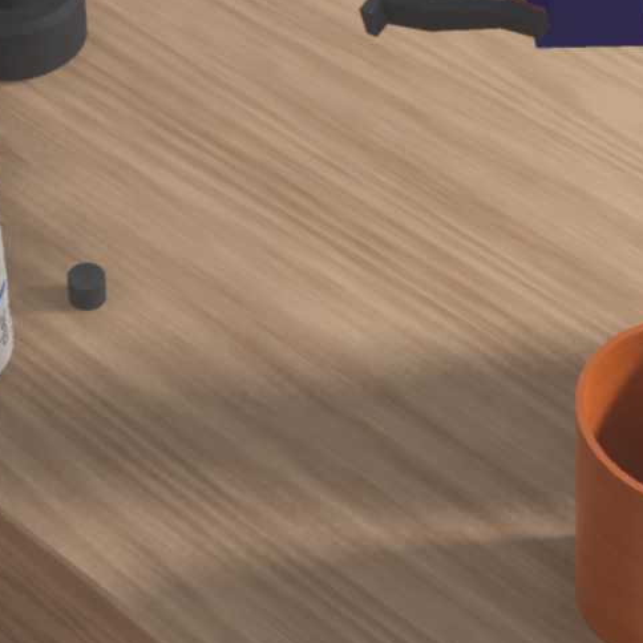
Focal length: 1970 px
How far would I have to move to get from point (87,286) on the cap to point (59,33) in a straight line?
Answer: 15.9 centimeters
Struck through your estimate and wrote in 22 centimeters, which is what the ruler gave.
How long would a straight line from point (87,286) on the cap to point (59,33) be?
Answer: 22 centimeters
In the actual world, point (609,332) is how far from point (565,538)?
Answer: 15.8 centimeters
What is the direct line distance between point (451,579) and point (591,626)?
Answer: 7.8 centimeters
